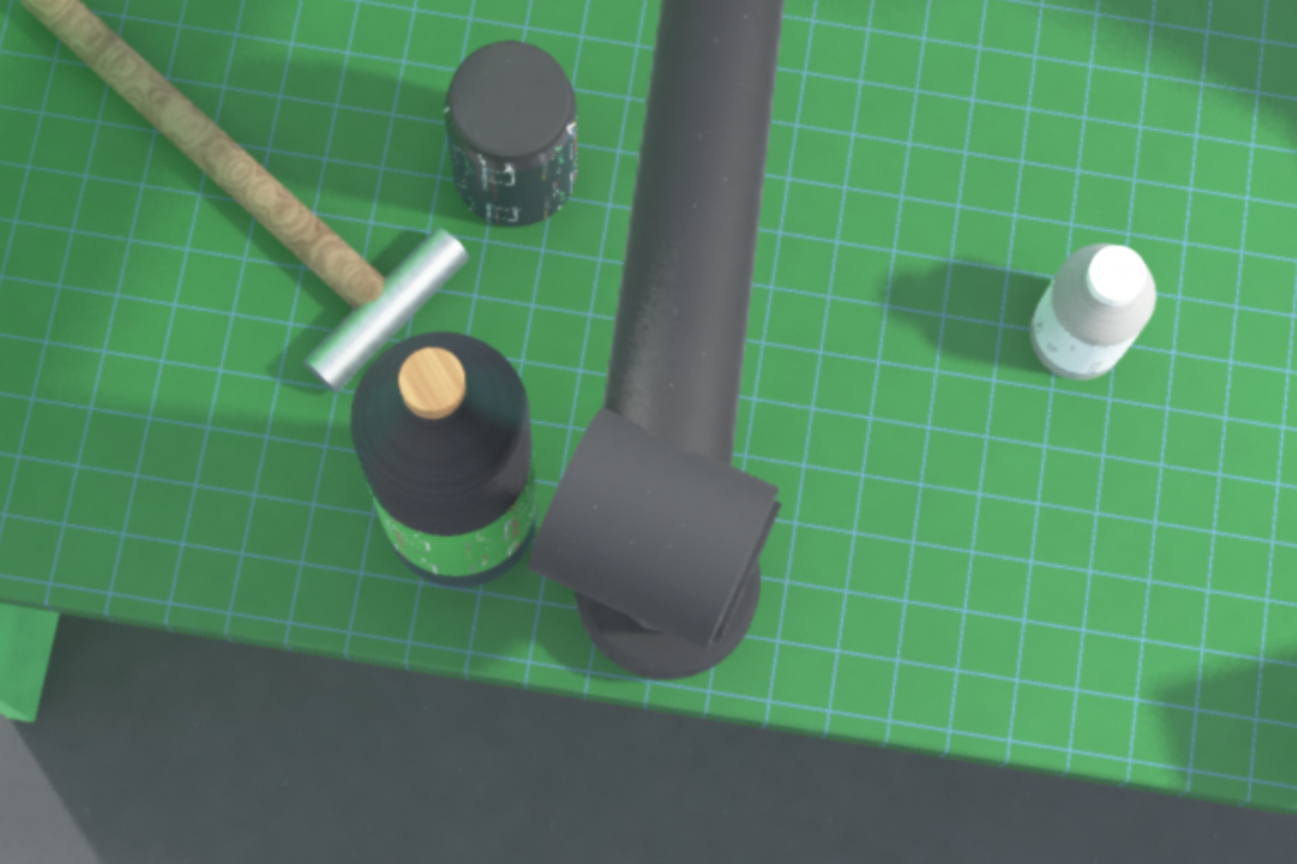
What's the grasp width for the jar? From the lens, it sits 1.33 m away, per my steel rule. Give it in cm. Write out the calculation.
Distance from the camera: about 133.0 cm (as stated)
Opposite edges: (448, 133), (576, 133)
Apparent size = 576 - 448 = 128 px
Focal length: about 2720 px
Real size = distance from the camera * apparent size / focal length = 133.0 * 128 / 2720 = 6.3 cm
